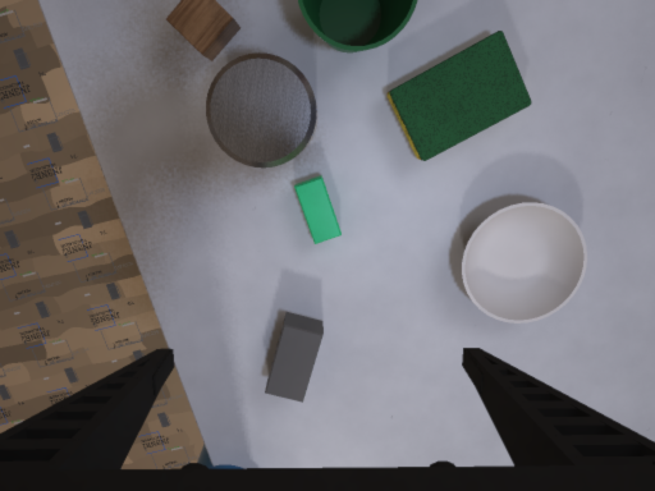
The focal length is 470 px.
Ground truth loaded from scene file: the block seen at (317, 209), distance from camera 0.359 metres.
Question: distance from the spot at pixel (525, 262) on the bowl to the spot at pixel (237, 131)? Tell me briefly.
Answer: Straight line: 0.257 metres.

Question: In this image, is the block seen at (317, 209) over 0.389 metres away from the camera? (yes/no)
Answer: No.

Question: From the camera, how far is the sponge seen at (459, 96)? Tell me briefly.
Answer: 0.339 metres from the camera.

